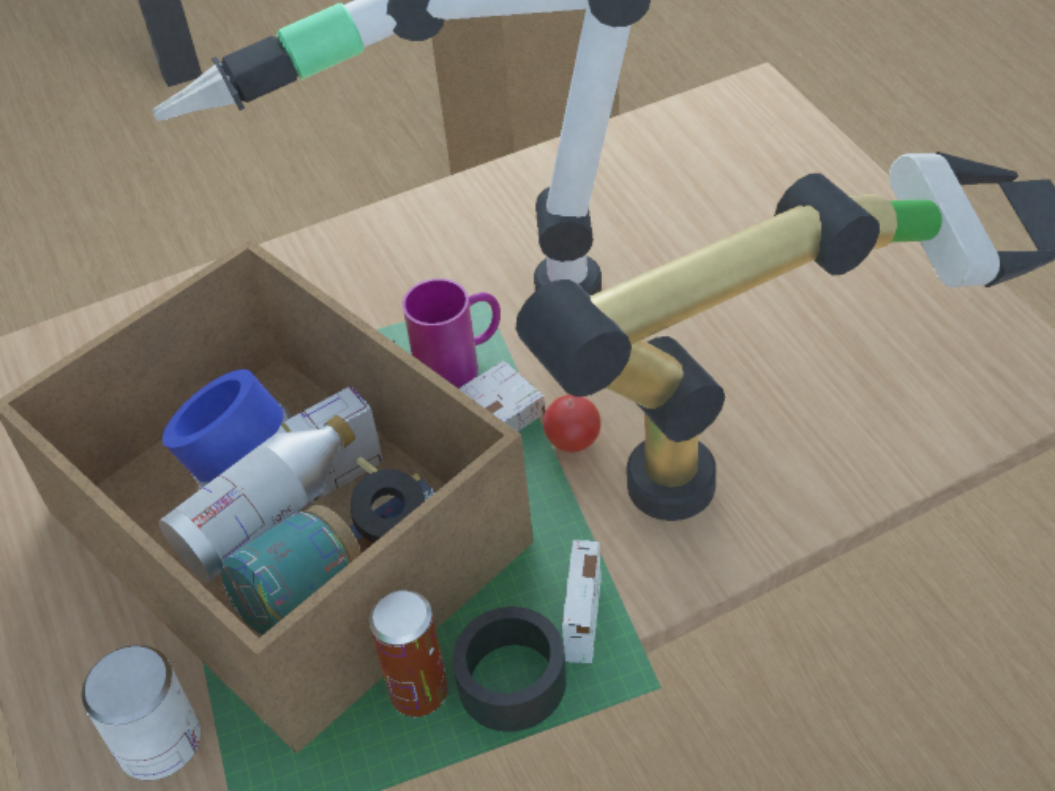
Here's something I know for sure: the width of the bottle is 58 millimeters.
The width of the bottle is 58 millimeters.
